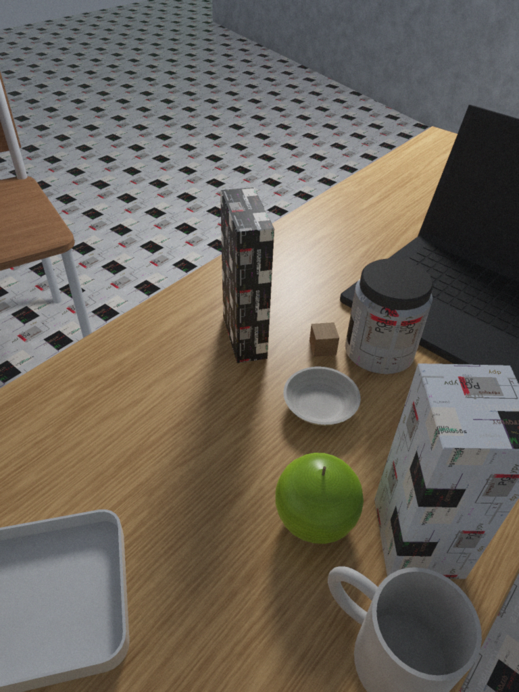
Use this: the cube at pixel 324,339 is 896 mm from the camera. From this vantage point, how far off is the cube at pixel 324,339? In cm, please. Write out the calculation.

Distance from the camera ≈ 89.6 cm (from the question)
So the depth is 89.6 cm.
